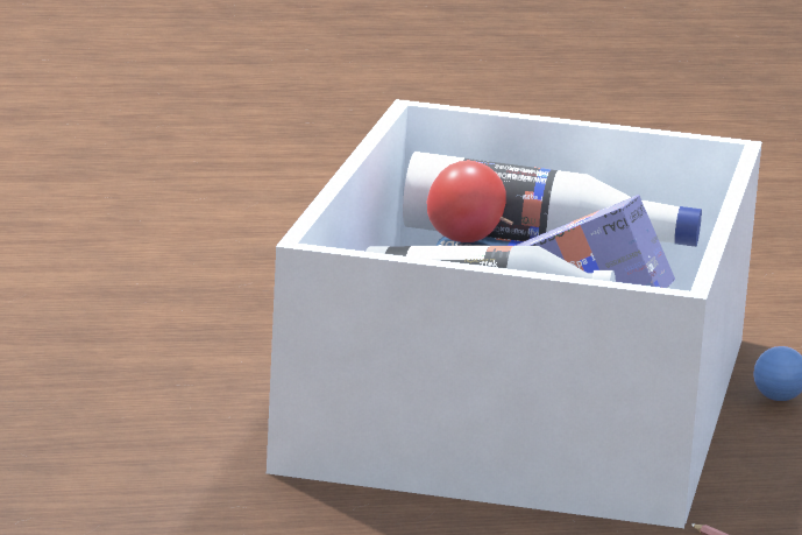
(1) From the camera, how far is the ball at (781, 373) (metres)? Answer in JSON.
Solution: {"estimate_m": 2.33}
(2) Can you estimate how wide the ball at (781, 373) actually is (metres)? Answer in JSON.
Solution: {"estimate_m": 0.04}
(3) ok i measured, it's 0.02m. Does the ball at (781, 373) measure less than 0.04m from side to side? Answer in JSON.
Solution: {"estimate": true}
